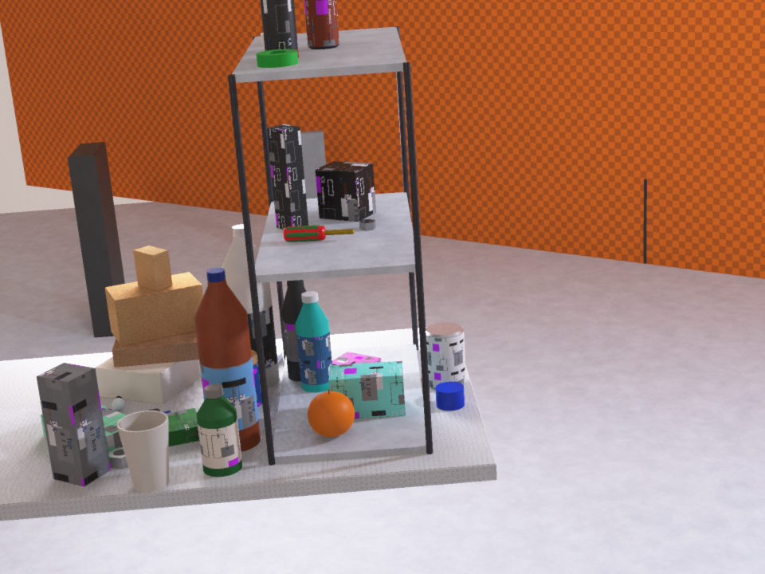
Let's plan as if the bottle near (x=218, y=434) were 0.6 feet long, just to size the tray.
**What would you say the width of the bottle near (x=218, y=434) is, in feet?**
It measures about 0.2 feet.

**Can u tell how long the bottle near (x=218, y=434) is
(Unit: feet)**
That's around 0.5 feet.

